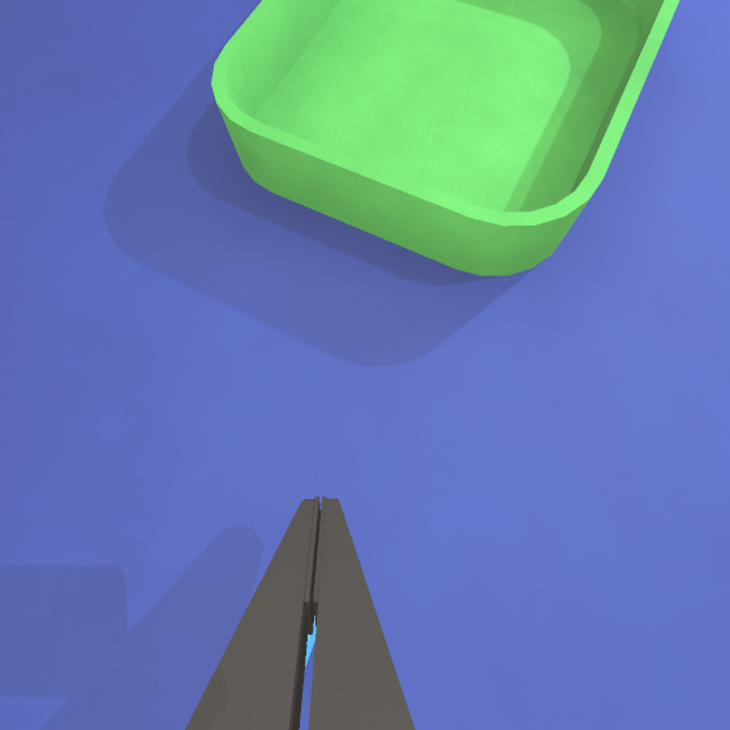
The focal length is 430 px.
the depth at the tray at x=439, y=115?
20.2cm
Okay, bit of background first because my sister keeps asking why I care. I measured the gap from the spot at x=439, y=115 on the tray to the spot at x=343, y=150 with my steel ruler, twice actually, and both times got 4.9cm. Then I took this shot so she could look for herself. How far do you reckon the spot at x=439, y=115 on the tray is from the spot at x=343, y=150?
4.9cm
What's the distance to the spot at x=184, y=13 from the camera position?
23.5cm
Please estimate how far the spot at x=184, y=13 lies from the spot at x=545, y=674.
34.4cm
